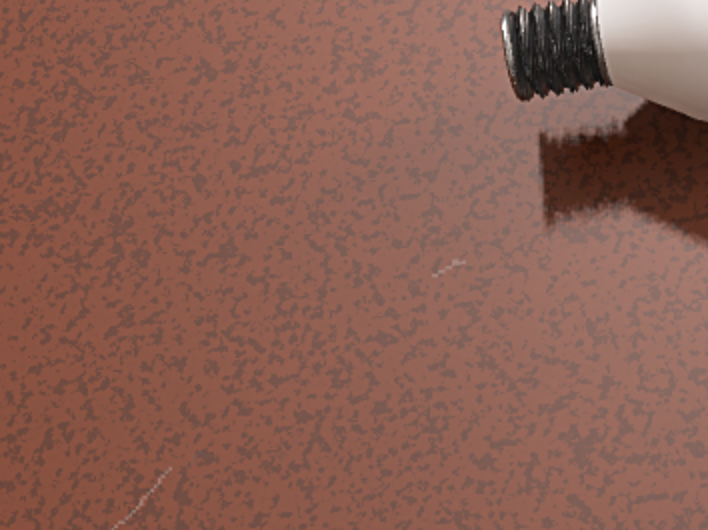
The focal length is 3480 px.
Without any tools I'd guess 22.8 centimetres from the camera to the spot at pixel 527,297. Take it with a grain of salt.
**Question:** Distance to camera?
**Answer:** Maybe 49.5 centimetres.

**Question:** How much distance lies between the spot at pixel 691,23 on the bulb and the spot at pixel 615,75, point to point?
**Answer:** 1.7 centimetres

